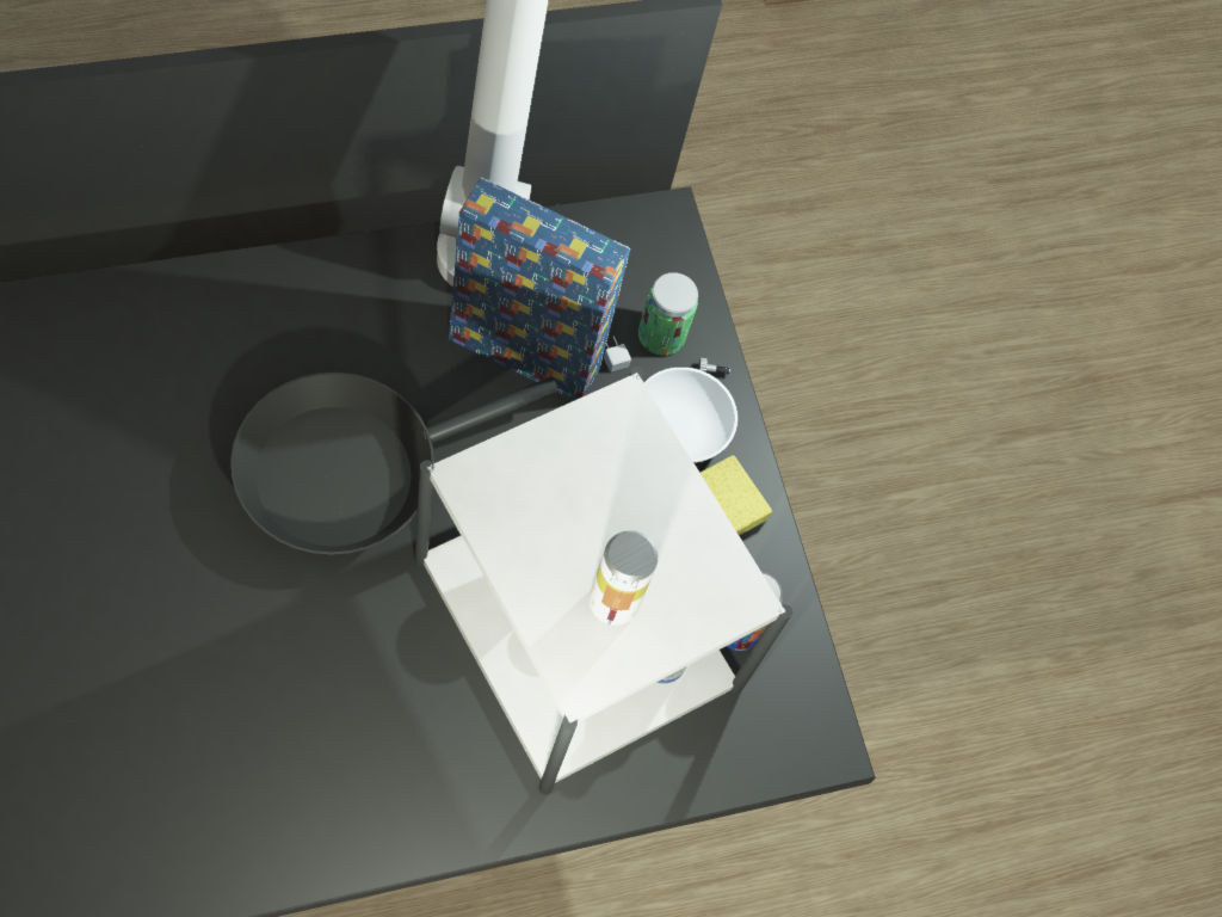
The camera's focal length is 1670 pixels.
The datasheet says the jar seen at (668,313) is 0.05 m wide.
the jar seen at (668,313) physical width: 0.05 m.
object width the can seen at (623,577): 0.04 m.
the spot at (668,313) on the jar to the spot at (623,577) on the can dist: 0.47 m.
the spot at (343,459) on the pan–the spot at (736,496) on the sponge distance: 0.41 m.
